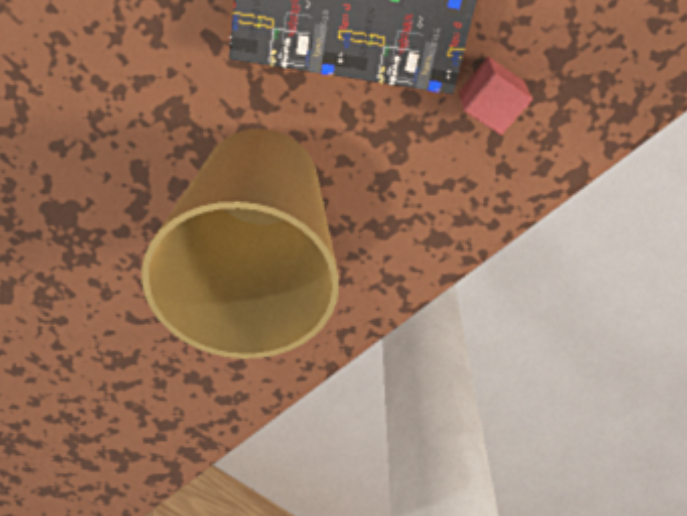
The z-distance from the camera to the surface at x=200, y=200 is 337 millimetres.
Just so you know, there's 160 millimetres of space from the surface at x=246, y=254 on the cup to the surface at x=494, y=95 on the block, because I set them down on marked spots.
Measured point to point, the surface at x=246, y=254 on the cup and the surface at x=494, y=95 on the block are 160 millimetres apart.
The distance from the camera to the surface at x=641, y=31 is 390 millimetres.
